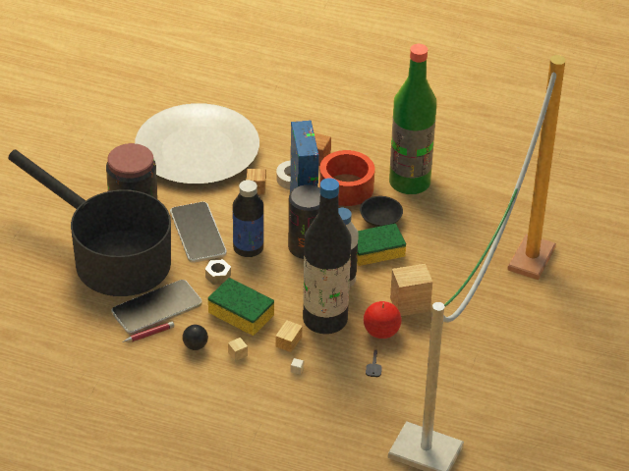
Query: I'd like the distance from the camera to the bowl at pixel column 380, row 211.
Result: about 11.4 ft
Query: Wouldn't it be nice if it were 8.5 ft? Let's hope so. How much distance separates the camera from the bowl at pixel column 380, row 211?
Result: about 11.4 ft
